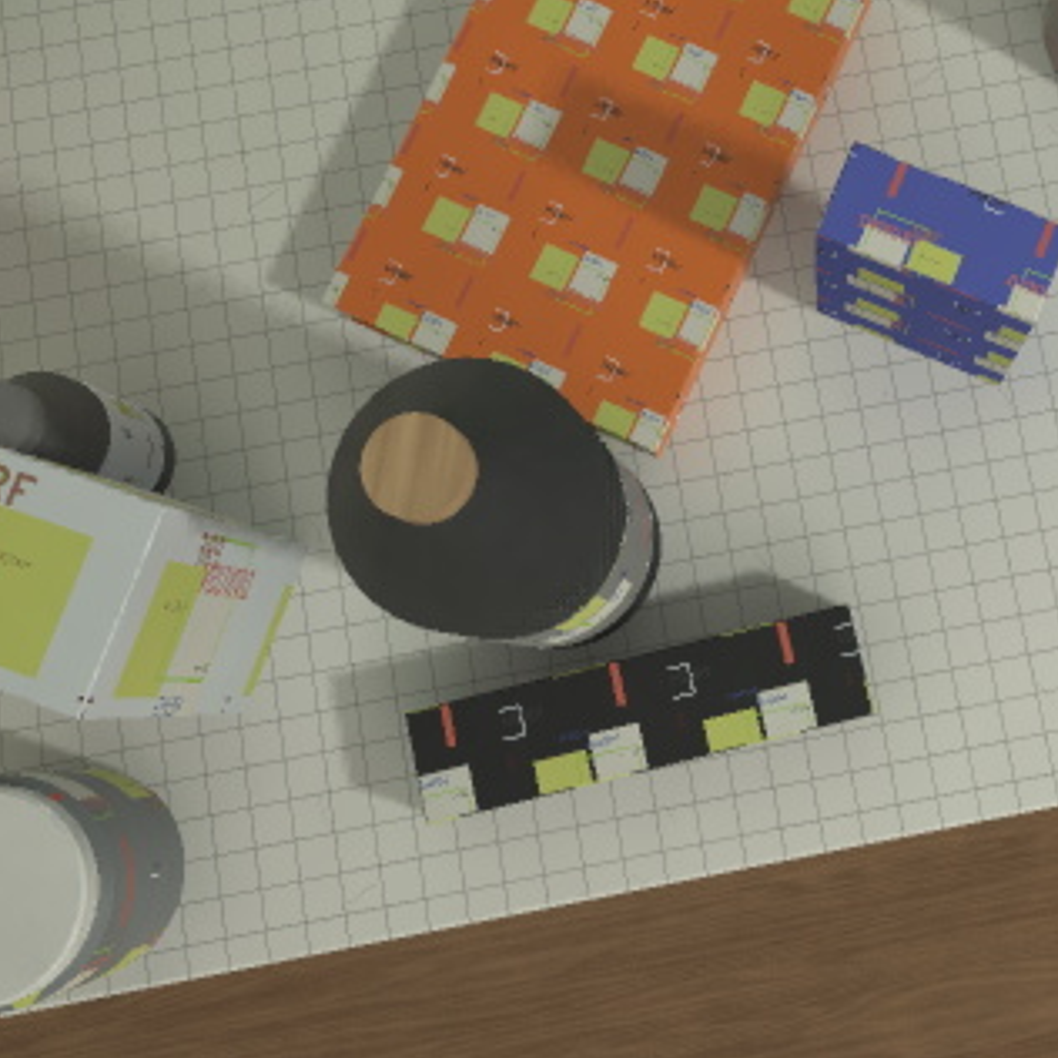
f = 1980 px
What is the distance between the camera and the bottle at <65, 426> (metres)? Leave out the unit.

0.76

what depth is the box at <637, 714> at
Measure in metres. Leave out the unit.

0.804

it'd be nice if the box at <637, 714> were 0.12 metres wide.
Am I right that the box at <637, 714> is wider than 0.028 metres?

yes

